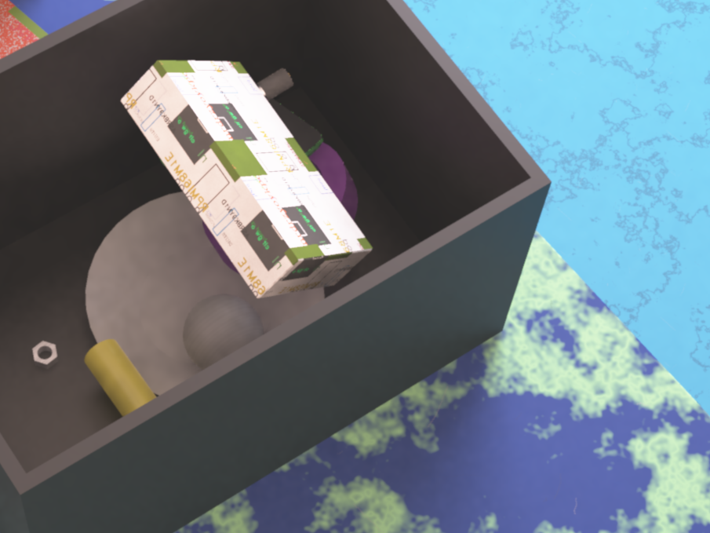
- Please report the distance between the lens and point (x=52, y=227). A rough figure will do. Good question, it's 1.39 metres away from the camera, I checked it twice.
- 1.39 metres
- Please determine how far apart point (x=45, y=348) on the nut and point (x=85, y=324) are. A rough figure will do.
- About 0.03 metres
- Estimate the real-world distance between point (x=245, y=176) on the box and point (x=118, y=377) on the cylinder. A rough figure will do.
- About 0.19 metres
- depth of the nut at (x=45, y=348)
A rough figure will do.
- About 1.34 metres
